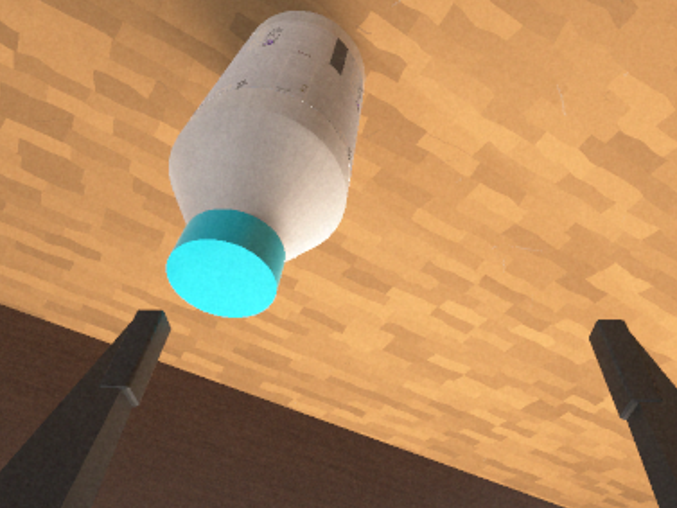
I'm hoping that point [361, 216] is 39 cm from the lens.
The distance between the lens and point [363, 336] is 37 cm.
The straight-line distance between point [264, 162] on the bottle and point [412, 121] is 13 cm.
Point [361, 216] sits 29 cm from the camera.
